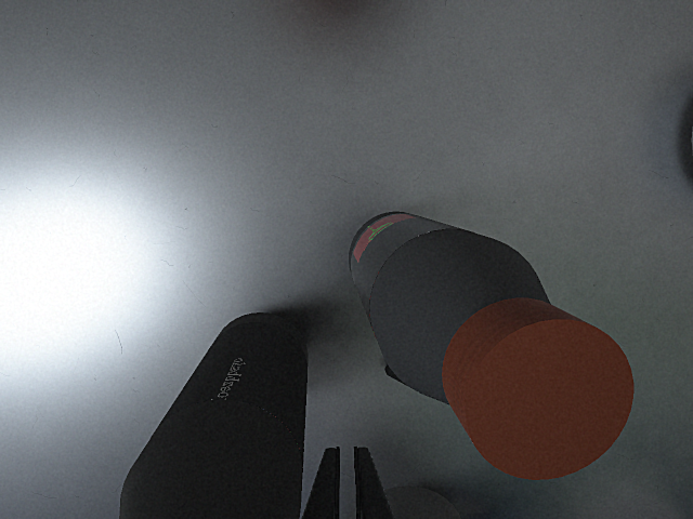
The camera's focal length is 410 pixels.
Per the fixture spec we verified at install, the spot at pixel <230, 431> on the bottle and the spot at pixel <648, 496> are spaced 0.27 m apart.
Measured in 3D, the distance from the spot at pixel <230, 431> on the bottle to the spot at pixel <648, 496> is 0.27 m.
